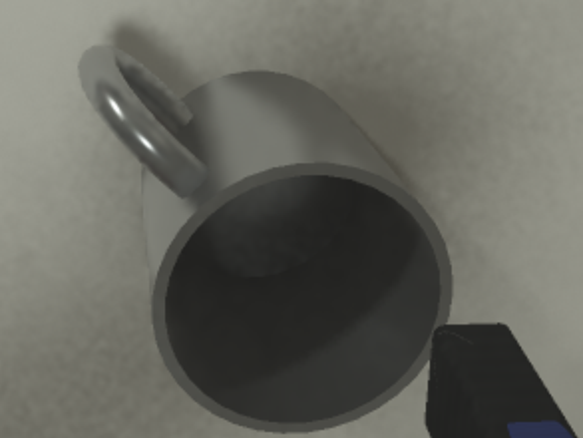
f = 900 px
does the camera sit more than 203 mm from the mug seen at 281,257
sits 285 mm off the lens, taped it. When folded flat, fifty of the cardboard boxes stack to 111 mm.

yes

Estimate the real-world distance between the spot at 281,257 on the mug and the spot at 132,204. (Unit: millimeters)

approx. 50 mm

